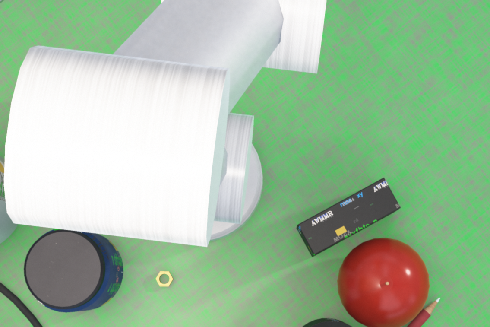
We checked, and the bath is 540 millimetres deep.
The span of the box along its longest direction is 82 millimetres.
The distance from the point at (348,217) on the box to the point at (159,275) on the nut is 176 millimetres.
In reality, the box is 28 millimetres wide.
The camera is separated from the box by 1097 millimetres.
